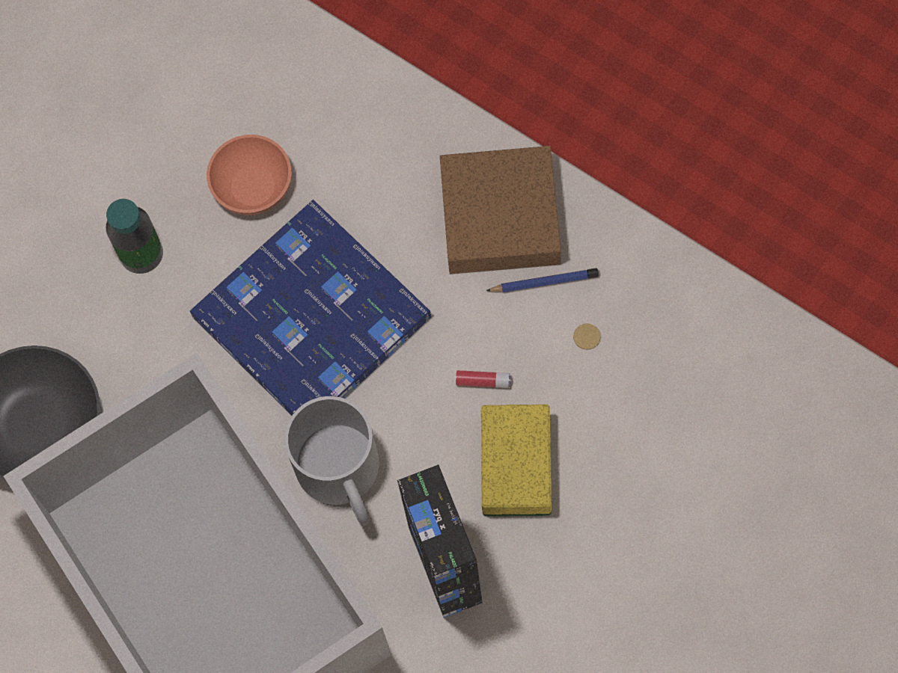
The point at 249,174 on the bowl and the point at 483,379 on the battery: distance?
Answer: 0.31 m.
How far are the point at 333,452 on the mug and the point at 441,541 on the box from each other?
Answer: 0.23 m.
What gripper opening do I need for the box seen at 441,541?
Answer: 0.04 m.
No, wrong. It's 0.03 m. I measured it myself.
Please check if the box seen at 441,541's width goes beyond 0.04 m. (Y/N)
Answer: N.
